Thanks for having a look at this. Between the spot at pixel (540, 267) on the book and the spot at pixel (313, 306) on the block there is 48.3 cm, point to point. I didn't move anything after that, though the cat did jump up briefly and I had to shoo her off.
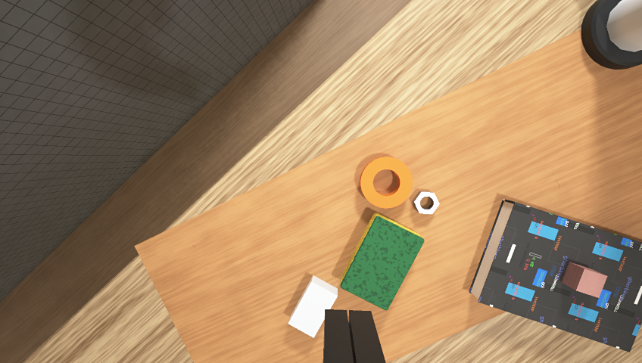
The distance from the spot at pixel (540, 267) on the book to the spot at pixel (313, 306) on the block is 48.3 cm.
